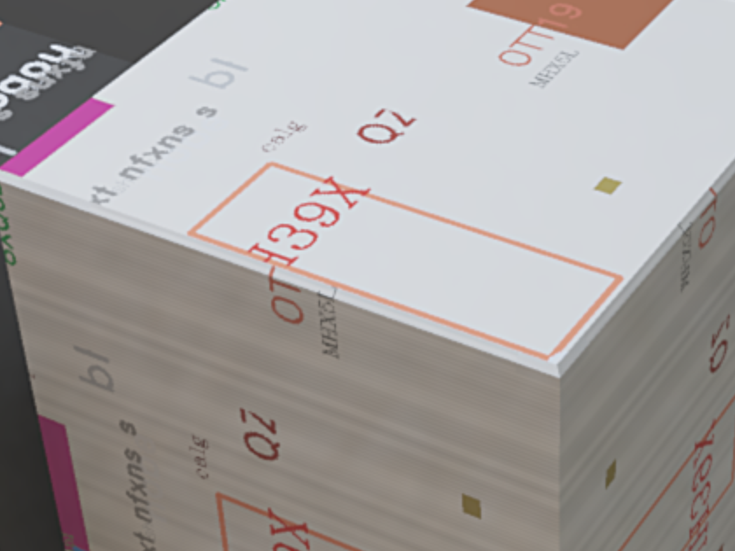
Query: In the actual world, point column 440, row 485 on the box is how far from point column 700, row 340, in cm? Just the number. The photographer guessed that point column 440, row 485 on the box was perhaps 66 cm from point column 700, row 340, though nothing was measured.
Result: 3.7
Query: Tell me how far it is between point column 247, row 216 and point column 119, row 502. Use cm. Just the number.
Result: 5
